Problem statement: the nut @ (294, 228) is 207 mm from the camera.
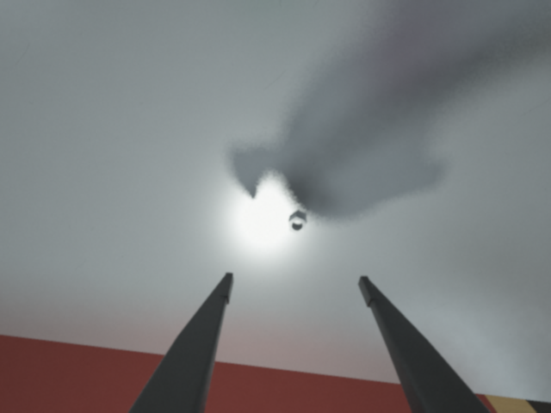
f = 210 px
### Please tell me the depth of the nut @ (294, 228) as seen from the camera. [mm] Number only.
207

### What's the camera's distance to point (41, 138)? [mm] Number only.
193

